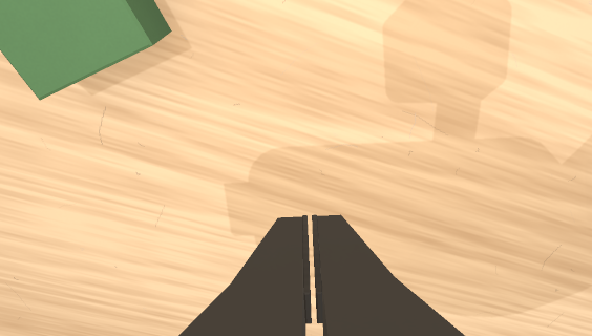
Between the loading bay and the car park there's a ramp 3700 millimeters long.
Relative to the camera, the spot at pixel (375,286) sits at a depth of 72 millimeters.
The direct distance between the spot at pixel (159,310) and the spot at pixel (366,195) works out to 115 millimeters.
